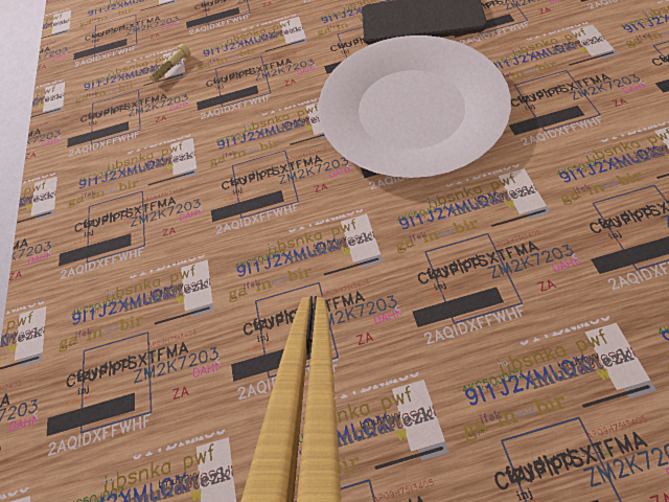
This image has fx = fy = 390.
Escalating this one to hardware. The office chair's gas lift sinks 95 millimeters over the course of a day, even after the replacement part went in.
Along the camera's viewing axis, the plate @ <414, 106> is 417 millimeters out.
